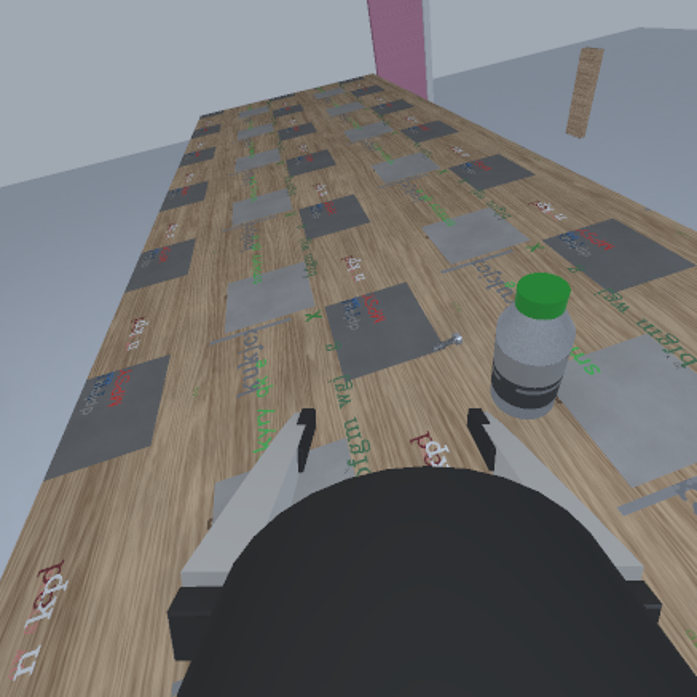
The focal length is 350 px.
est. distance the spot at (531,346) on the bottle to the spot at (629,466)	11cm.
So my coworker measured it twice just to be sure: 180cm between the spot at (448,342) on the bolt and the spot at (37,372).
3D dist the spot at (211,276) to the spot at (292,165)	40.1cm.
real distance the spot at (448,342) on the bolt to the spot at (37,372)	180cm.
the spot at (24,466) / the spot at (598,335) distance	157.2cm.
